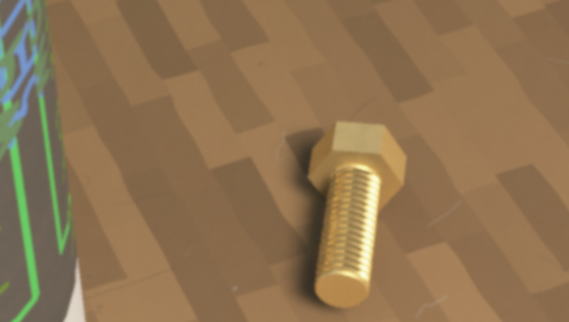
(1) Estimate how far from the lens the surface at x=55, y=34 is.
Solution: 0.401 meters
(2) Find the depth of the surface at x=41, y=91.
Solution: 0.263 meters
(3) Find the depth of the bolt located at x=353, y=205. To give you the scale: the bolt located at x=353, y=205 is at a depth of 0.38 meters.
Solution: 0.38 meters
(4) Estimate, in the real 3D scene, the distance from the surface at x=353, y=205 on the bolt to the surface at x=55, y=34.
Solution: 0.096 meters
